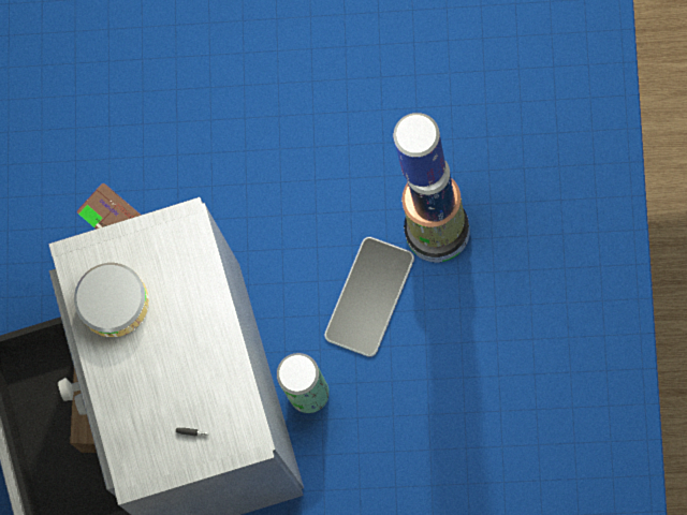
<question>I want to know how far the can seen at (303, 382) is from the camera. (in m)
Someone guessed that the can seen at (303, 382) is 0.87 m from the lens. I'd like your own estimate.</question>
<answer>I'd estimate 2.92 m.</answer>
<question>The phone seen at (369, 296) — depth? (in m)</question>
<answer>3.07 m.</answer>
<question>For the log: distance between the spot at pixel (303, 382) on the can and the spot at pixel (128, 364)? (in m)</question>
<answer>The distance is about 0.25 m.</answer>
